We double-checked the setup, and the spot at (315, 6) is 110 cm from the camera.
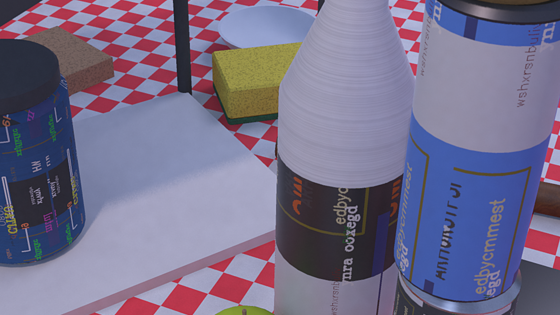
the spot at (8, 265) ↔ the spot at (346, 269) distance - 28.8 cm
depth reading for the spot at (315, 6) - 110 cm
